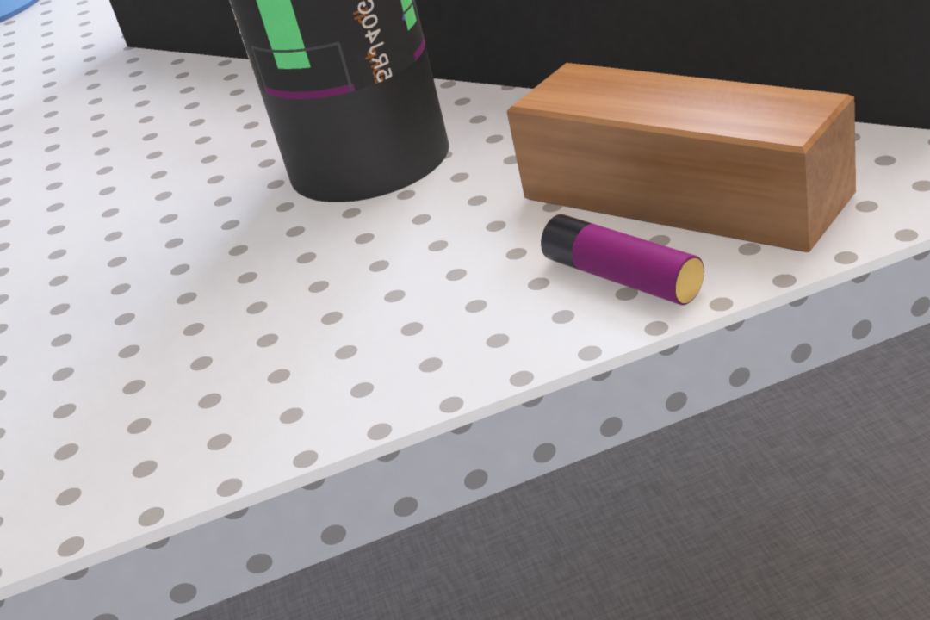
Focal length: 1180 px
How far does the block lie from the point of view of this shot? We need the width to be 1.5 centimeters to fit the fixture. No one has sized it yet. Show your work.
Actual size: about 4.7 cm
Edge pixels: (672, 226), (689, 77)
Size in pixels = sqrt((689 - 672)^2 + (226 - 77)^2) = 150 px
Depth = focal length * actual size / size in pixels = 1180 * 4.7 / 150 = 37.0 cm
